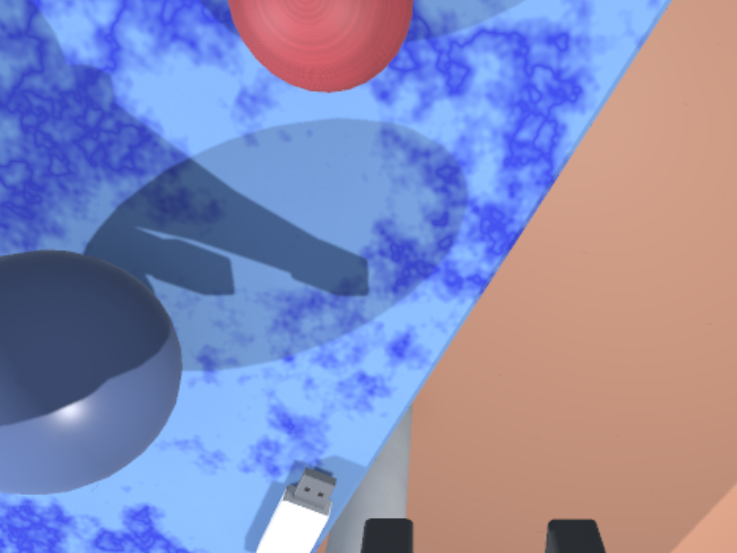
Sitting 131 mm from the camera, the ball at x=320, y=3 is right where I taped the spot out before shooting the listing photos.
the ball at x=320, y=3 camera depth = 131 mm
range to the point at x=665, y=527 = 1017 mm
